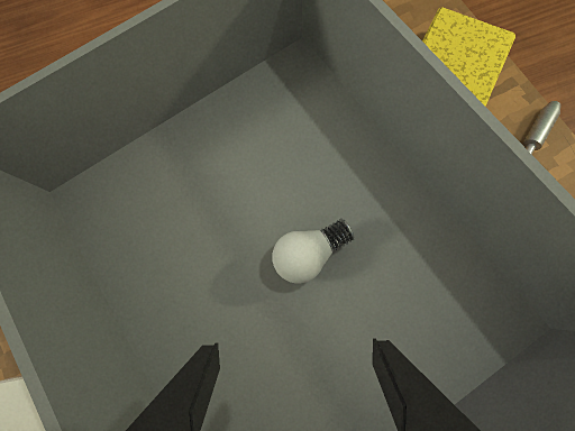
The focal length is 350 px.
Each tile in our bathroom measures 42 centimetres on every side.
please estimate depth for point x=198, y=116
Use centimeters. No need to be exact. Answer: Relative to the camera, point x=198, y=116 sits at a depth of 27 centimetres.
